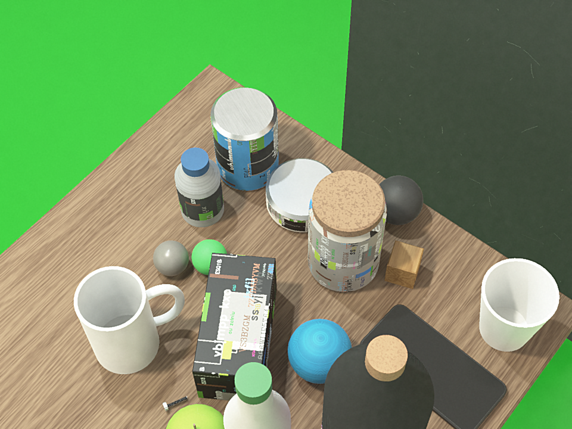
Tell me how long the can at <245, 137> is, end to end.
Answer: About 12.5 cm, I think.
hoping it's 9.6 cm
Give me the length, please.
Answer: Probably 12.5 cm.
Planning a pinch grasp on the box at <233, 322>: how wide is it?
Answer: Maybe 7.4 cm.
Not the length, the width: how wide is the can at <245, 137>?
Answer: 7.2 cm wide.
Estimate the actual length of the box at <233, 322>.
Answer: 15.1 cm or so.
